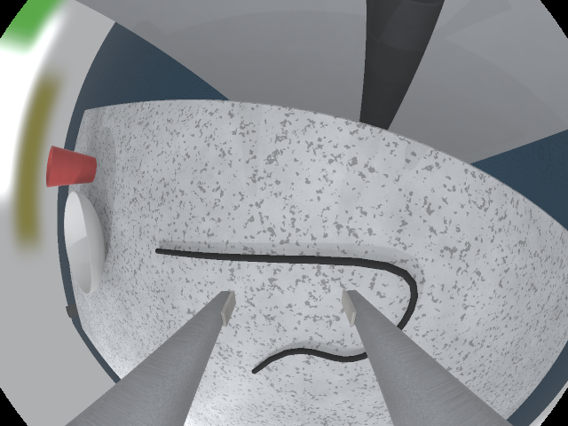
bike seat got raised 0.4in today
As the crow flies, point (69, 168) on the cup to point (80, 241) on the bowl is 6.4in.
